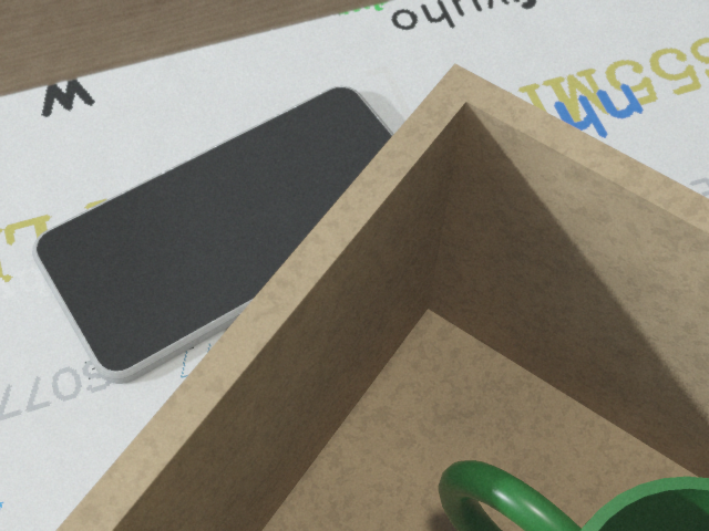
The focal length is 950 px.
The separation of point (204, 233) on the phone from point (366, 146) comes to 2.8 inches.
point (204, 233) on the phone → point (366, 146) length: 2.8 inches
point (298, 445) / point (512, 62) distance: 7.8 inches
